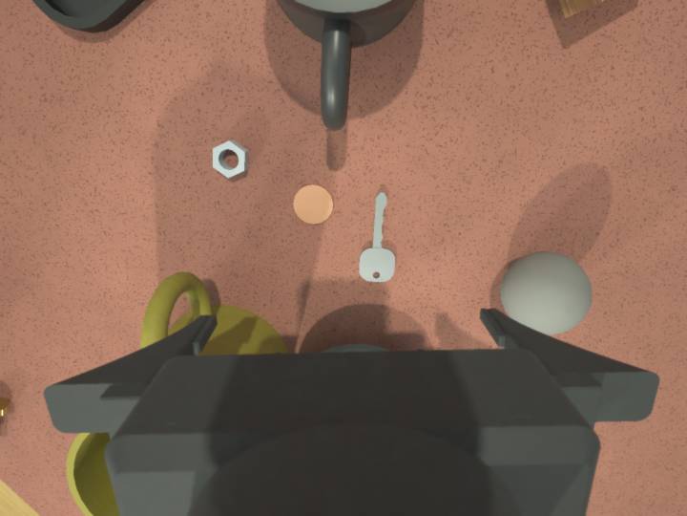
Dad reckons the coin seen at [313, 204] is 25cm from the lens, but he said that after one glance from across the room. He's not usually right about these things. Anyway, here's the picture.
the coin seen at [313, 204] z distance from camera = 23cm.
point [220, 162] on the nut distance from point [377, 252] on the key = 9cm.
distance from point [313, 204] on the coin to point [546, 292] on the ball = 12cm.
